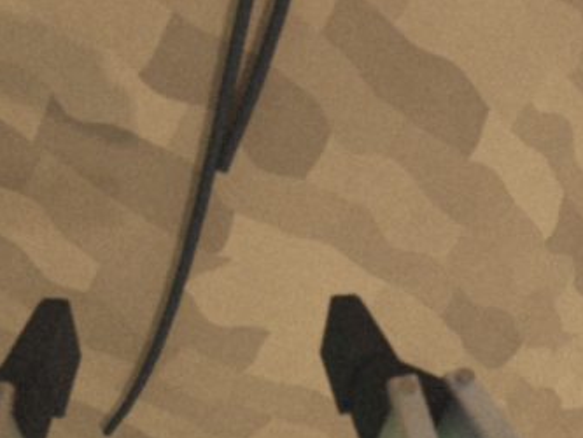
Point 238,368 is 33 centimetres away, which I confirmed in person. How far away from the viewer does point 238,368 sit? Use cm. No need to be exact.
33
